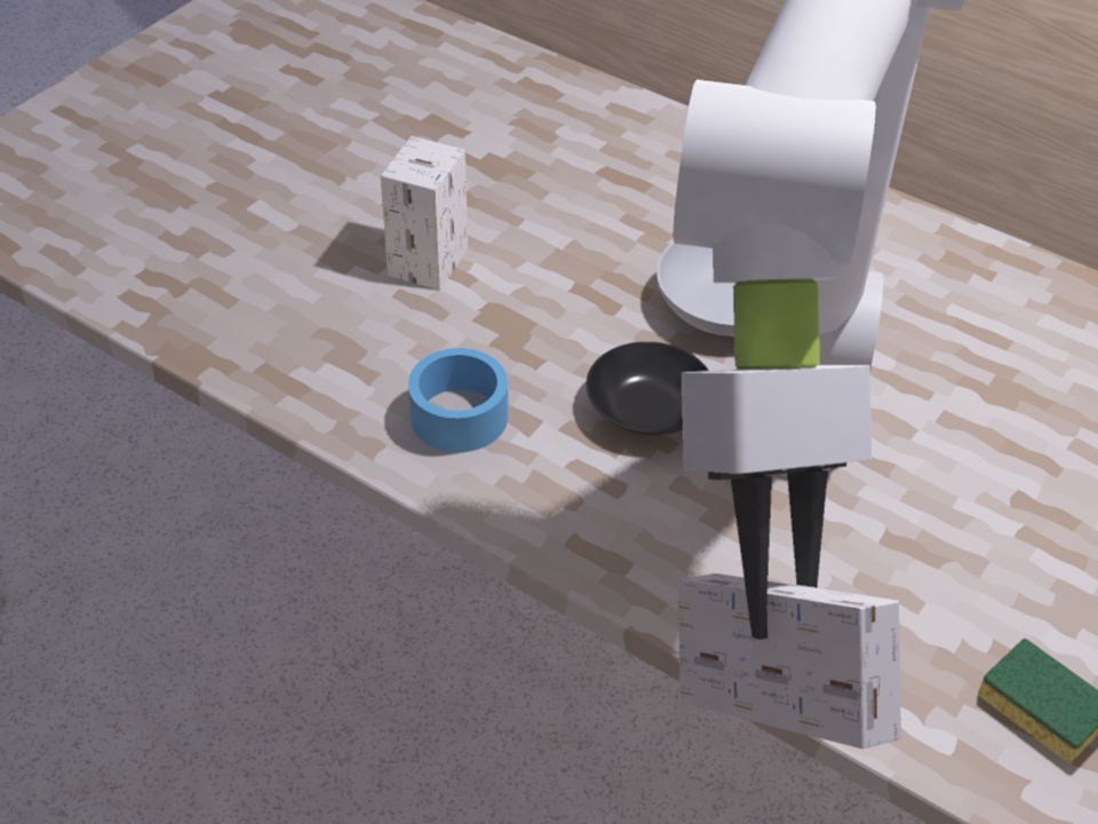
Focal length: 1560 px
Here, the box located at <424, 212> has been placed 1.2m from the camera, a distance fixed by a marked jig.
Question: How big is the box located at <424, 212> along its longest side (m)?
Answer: 0.1m.

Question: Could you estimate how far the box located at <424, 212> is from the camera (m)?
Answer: Based on your figure, 1.2m.

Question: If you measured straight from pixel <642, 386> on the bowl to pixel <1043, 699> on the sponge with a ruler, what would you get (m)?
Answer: It comes to 0.4m.

